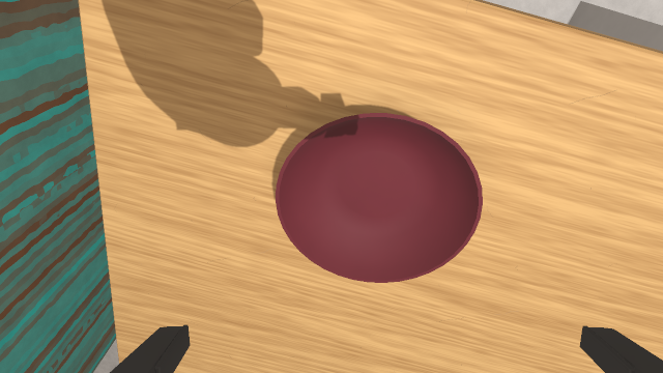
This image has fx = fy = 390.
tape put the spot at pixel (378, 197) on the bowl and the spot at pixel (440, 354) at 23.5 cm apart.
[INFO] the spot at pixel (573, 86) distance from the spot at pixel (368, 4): 15.9 cm
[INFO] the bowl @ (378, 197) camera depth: 34.6 cm
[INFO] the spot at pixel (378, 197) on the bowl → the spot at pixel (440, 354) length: 23.5 cm
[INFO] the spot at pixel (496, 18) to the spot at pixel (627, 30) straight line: 81.7 cm
